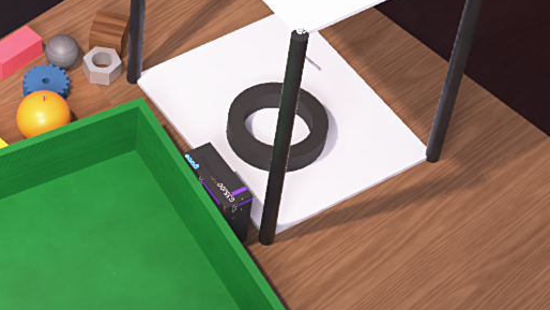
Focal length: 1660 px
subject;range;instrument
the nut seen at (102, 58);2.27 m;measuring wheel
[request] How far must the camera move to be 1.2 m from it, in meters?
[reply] 1.07 m.
